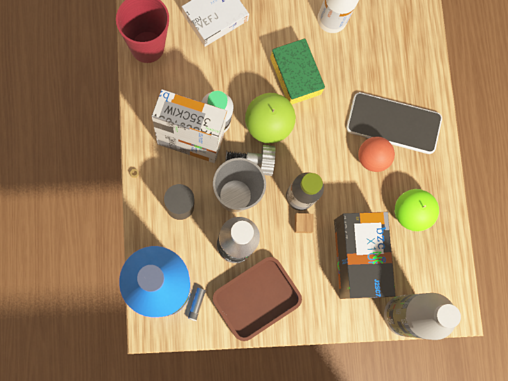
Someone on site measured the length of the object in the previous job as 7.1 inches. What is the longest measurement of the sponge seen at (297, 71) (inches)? 3.8 inches
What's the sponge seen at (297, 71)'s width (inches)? 2.5 inches
